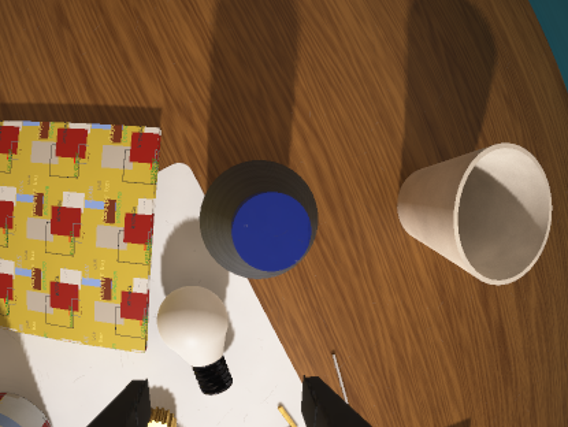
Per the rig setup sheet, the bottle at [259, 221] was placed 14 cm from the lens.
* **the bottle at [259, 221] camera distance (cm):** 14
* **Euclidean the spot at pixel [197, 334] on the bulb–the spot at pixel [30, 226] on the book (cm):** 14.5
